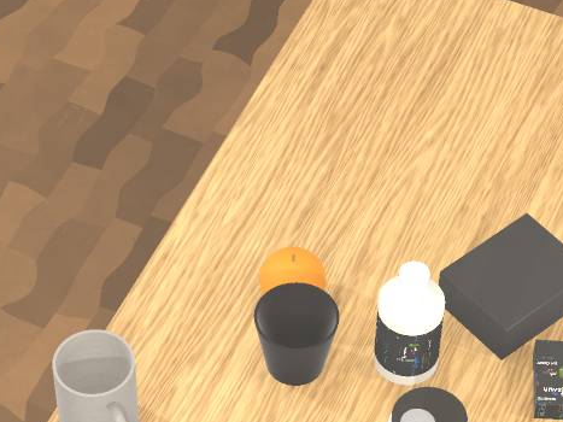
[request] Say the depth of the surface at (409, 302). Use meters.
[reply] 2.05
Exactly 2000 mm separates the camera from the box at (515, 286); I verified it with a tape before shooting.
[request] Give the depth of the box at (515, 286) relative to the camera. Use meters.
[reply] 2
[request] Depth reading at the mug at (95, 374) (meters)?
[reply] 1.95
